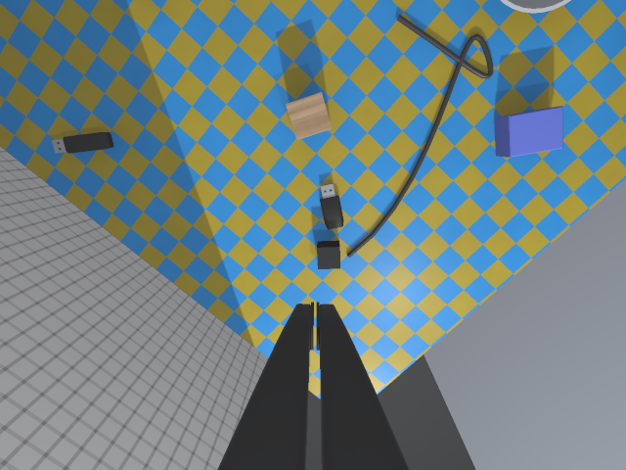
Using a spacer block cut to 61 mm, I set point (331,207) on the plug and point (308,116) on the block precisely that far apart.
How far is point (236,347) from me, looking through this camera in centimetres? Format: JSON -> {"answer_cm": 36.6}
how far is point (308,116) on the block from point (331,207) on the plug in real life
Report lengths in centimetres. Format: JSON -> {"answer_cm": 6.1}
